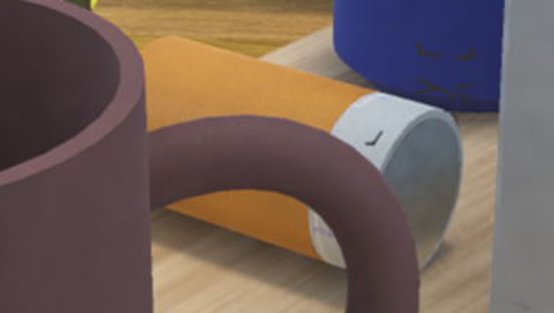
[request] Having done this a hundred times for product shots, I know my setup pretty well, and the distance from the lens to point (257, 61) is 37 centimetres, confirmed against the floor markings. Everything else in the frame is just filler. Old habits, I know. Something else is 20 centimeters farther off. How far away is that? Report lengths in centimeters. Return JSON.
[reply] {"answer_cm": 57}
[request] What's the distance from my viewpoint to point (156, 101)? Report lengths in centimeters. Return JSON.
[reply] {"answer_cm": 36.6}
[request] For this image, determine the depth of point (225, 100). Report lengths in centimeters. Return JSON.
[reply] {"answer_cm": 36}
